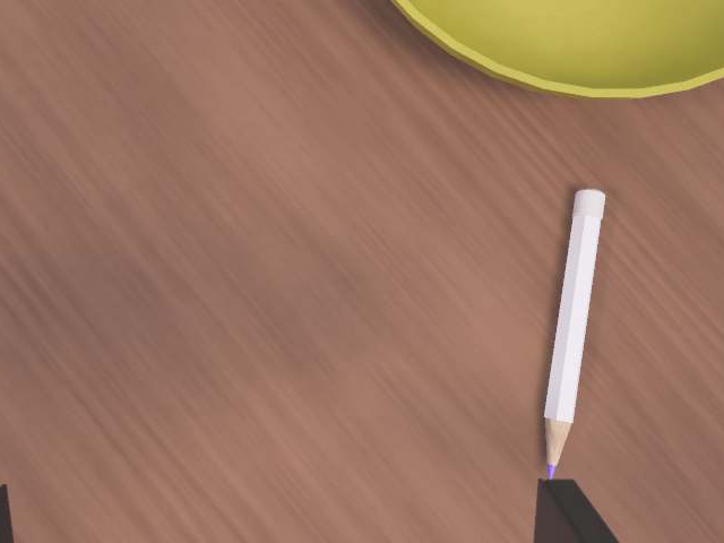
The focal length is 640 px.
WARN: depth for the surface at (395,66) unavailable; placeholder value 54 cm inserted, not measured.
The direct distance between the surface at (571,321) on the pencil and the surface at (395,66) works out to 12.2 cm.
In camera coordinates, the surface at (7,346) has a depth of 22.9 cm.
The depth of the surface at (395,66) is 26 cm.
